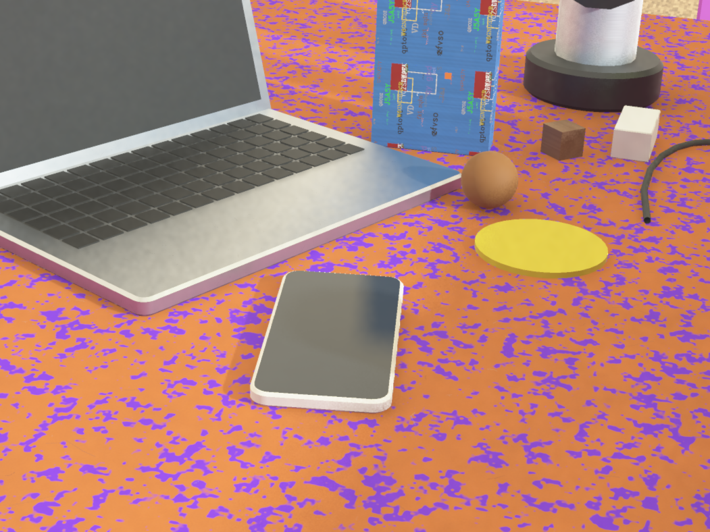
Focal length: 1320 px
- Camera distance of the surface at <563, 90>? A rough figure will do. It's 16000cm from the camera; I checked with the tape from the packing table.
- I think there's been a mix-up: it looks like 113cm, not 16000cm.
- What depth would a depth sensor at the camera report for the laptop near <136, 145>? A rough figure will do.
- About 97cm
